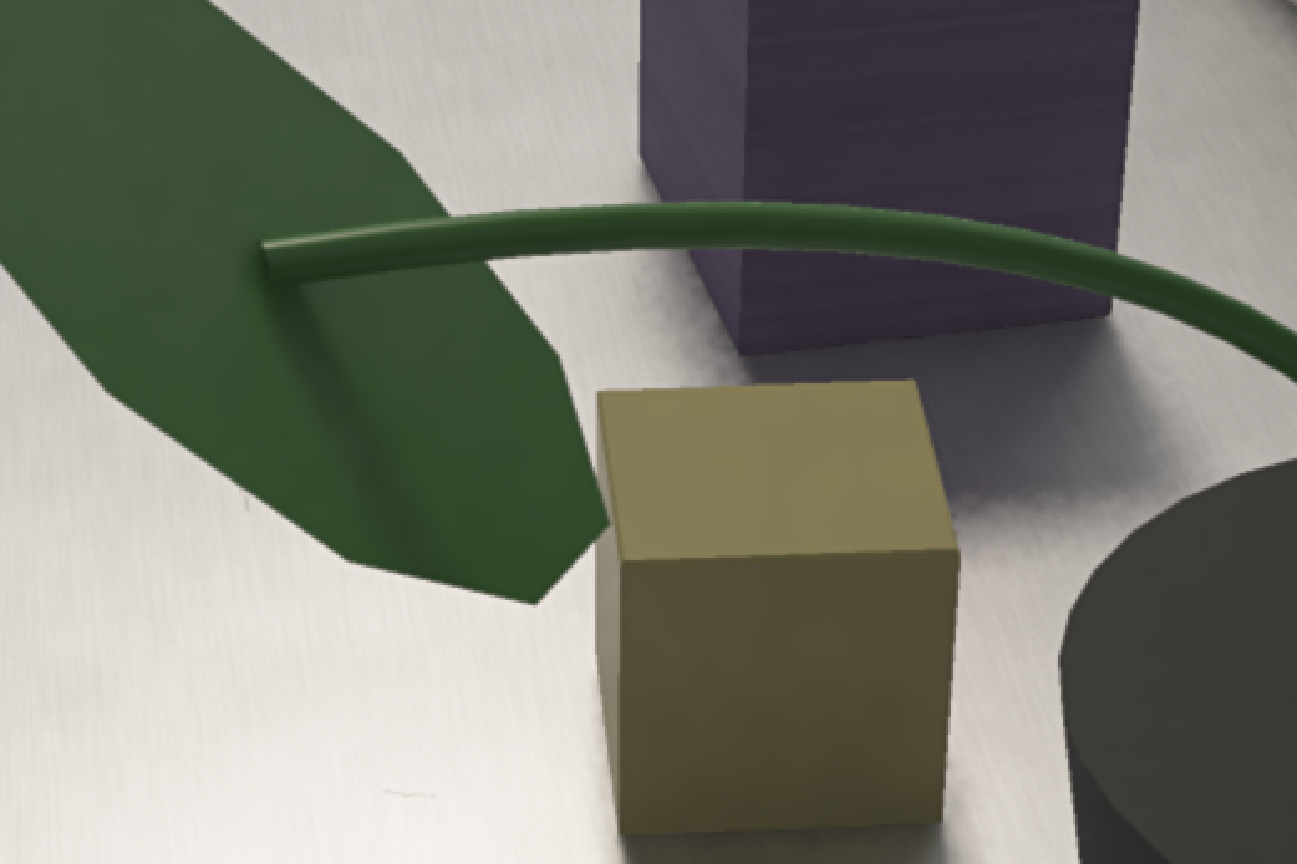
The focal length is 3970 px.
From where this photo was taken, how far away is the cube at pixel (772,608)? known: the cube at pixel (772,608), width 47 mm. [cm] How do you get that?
True size = 4.7 cm, as given
Endpoints: (597, 613), (958, 601)
Size in pixels = √((958 - 597)² + (613 - 601)²) = 361 px
Distance from the camera = focal length × true size / size in pixels = 3970 × 4.7 / 361 = 51.7 cm
